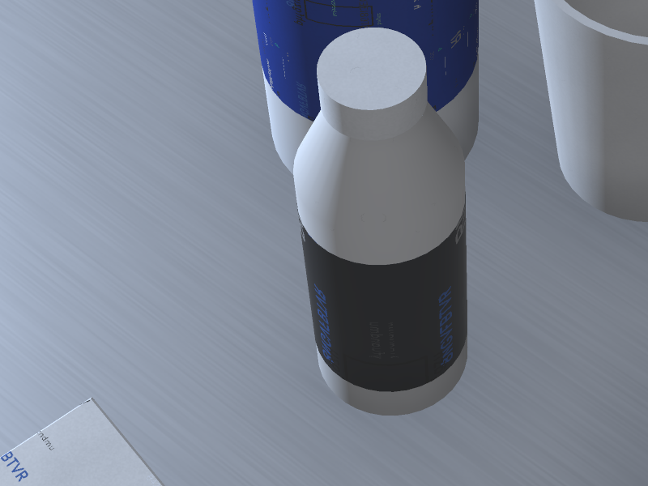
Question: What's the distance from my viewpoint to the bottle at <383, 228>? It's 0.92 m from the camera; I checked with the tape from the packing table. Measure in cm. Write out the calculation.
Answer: Distance from the camera = 92.0 cm (given)
No estimate is needed, so the answer is 92.0 cm.
